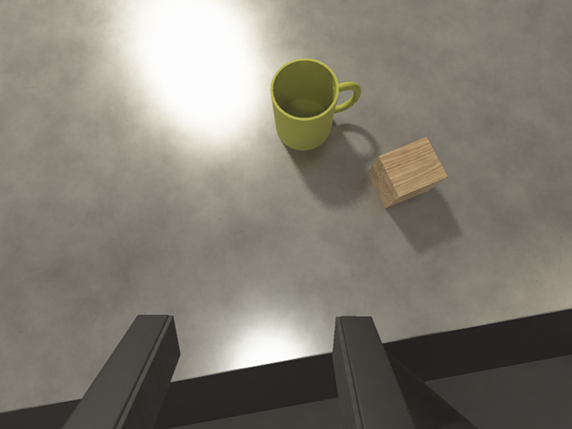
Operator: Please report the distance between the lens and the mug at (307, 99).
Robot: 47.8 centimetres
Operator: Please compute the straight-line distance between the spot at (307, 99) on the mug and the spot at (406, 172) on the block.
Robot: 19 centimetres
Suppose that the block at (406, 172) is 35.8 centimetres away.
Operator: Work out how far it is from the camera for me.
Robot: 35.8 centimetres
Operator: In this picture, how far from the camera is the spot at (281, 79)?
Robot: 37.7 centimetres
